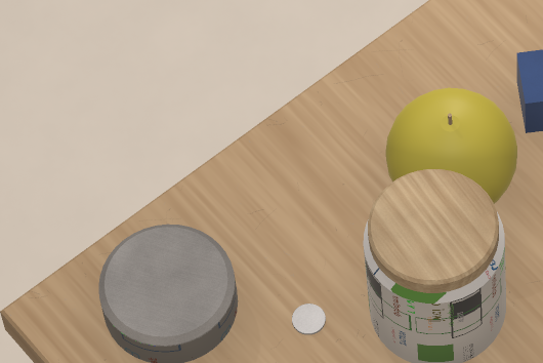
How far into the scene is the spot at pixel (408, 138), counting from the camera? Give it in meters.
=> 2.3
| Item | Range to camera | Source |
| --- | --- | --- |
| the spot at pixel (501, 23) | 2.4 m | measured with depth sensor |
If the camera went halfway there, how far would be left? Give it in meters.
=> 1.2
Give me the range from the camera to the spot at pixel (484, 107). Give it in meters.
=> 2.3
